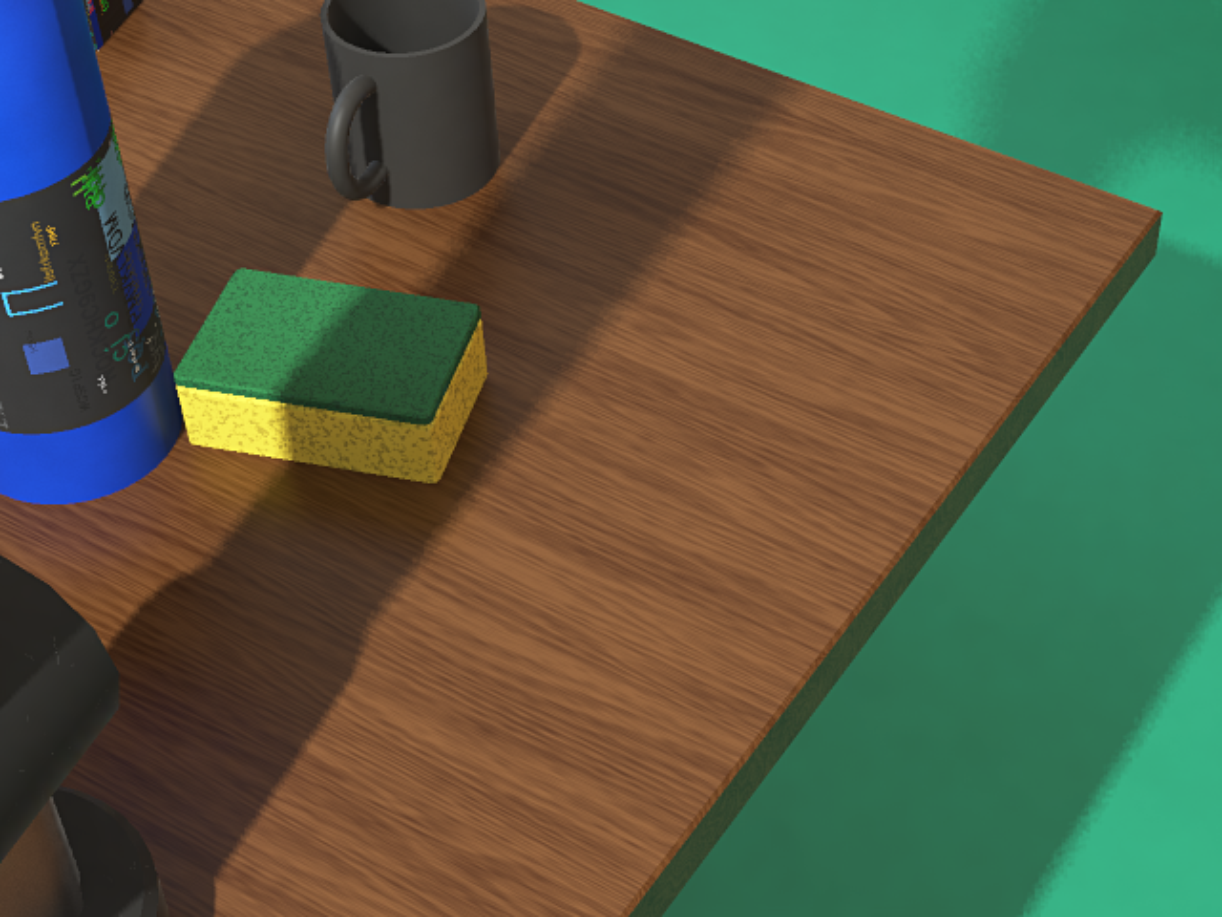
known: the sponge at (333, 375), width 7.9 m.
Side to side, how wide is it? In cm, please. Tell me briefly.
About 7.9 centimetres, going by the photo. Is 7.9 m a typo?
